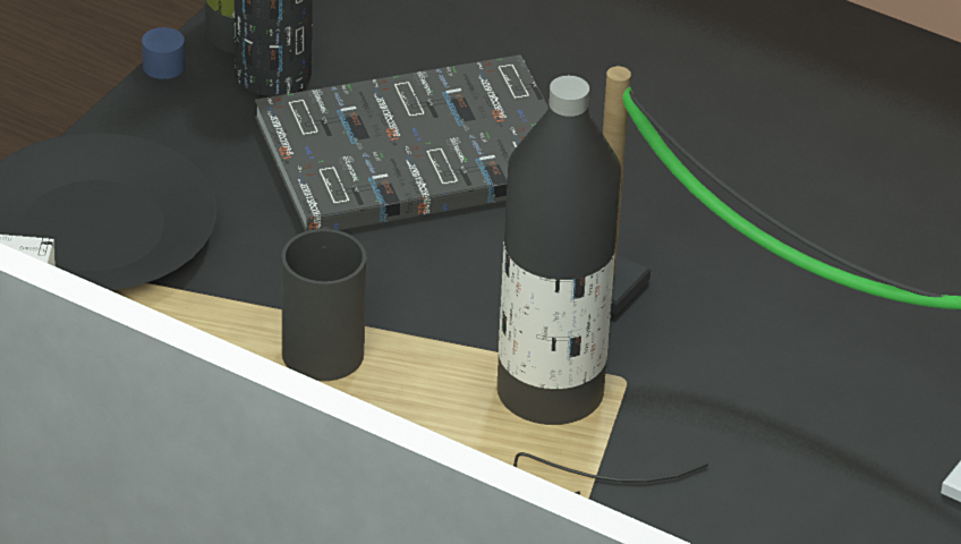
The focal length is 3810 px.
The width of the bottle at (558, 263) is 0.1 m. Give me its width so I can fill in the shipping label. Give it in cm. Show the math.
Actual size ≈ 10.0 cm (as stated)
No estimate is needed, so the answer is 10.0 cm.
